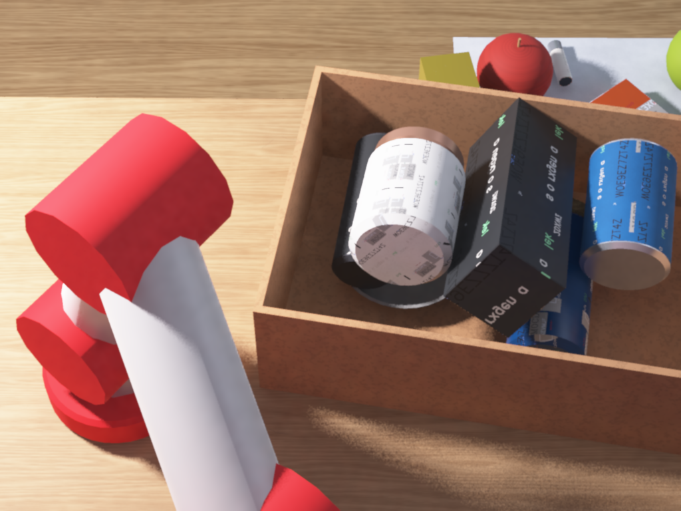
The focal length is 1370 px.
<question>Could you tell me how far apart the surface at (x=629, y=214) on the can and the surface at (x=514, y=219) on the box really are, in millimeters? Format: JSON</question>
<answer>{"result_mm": 114}</answer>
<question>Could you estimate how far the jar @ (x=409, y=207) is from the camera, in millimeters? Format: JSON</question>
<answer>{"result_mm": 1063}</answer>
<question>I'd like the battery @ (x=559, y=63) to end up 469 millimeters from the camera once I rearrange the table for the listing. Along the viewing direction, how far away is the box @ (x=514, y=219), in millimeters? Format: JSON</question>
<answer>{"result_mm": 1061}</answer>
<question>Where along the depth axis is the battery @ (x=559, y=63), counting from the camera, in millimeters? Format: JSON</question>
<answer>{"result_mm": 1353}</answer>
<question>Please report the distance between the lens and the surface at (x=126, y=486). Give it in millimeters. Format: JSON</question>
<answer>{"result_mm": 1109}</answer>
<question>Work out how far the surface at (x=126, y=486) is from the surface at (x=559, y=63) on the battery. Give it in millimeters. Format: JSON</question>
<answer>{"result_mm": 593}</answer>
